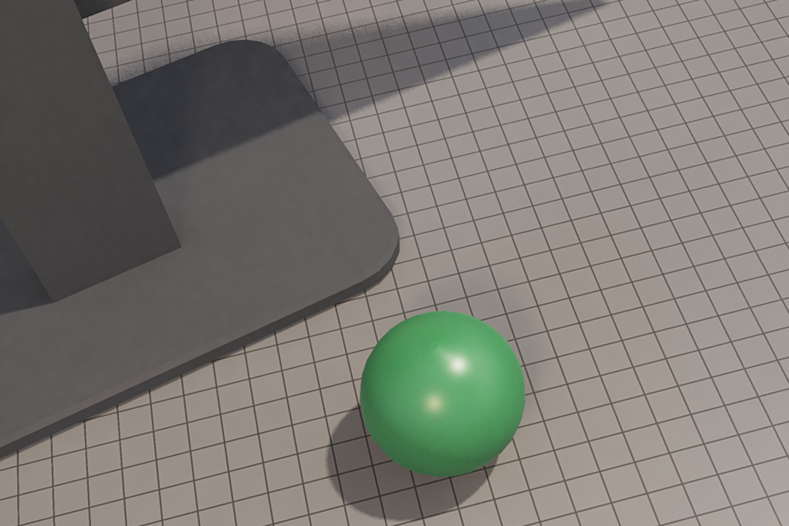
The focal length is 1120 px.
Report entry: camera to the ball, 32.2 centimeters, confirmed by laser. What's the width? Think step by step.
Distance from the camera = 32.2 cm, as given
Opposite edges: (360, 393), (524, 393)
Span in pixels = 524 − 360 = 164 px
True span = distance from the camera × span in pixels ÷ focal length = 32.2 × 164 ÷ 1120 = 4.7 cm
